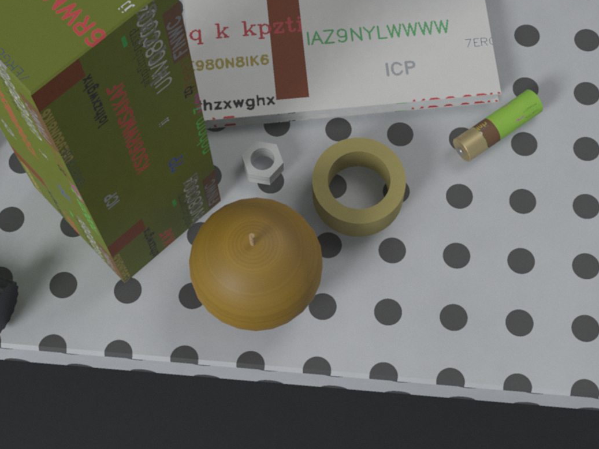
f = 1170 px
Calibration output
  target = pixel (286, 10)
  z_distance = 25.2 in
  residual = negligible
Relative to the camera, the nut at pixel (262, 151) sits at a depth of 24.2 in.
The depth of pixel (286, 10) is 25.2 in.
